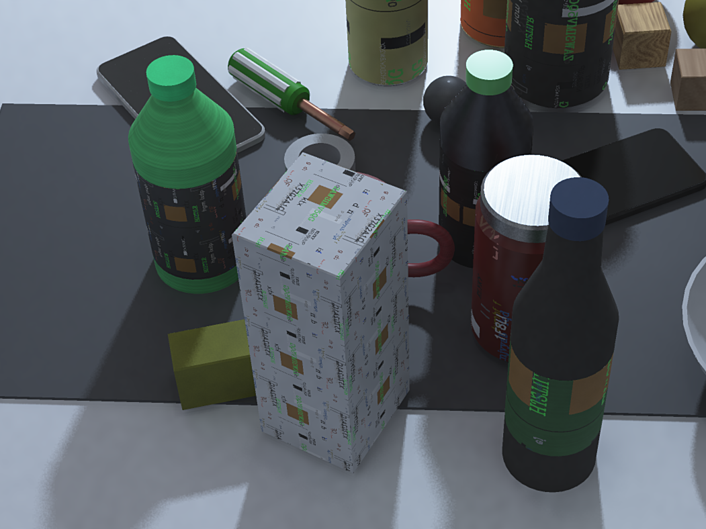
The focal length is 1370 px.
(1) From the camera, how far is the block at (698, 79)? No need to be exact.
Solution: 1.06 metres
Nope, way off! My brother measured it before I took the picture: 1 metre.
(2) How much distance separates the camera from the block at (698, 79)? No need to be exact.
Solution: 1 metre
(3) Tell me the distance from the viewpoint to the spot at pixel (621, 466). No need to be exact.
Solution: 0.81 metres
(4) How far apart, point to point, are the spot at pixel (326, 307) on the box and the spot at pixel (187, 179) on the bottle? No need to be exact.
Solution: 0.17 metres
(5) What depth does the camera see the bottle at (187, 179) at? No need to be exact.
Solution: 0.84 metres
